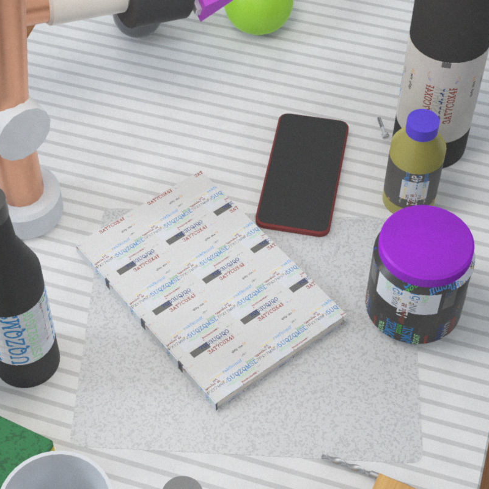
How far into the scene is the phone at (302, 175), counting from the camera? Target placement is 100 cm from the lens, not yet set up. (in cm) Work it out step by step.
Actual size ≈ 7.4 cm
Edge pixels: (267, 167), (338, 181)
Apparent size = √((338 - 267)² + (181 - 167)²) = 72 px
Focal length ≈ 1180 px
Depth = focal length · actual size / apparent size = 1180 · 7.4 / 72 = 121.3 cm
